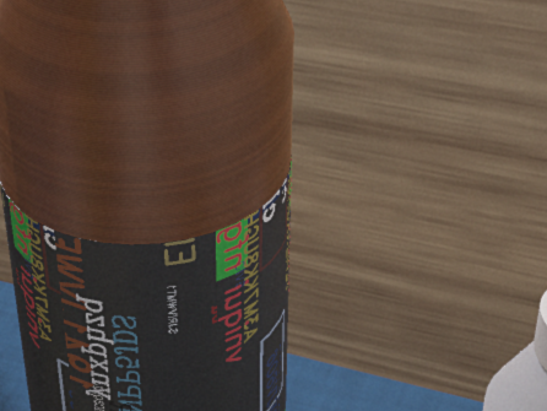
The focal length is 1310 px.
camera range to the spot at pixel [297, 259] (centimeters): 64.1
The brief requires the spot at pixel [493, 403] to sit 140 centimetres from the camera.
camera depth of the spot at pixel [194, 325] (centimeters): 32.8
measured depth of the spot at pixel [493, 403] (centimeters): 36.2
